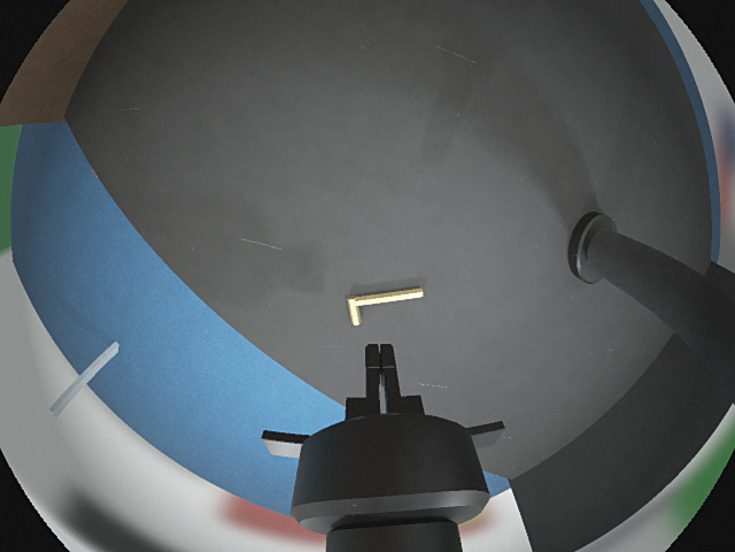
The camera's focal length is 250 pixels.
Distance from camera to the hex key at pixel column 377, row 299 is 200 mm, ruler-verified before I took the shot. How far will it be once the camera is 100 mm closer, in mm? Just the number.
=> 100
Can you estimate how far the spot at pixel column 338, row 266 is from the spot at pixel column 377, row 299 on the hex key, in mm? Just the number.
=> 41
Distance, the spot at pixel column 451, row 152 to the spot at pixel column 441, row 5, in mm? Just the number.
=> 139
